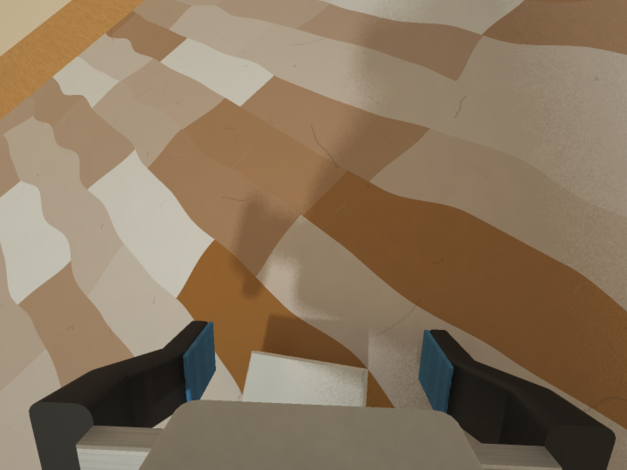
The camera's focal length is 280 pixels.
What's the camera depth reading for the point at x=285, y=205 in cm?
18
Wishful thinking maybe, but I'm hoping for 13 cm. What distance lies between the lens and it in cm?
18
